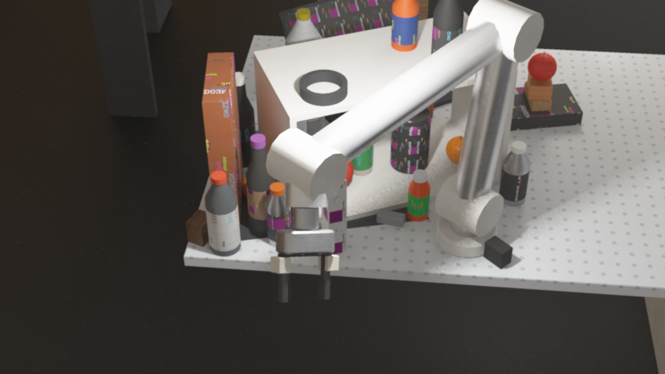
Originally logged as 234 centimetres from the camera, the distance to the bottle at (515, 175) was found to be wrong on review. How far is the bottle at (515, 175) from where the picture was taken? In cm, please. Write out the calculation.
True size ≈ 5.7 cm
Edge pixels: (502, 171), (528, 175)
Apparent size = √((528 − 502)² + (175 − 171)²) = 26 px
Focal length ≈ 1010 px
Distance from the camera = focal length × true size / apparent size = 1010 × 5.7 / 26 = 221.4 cm
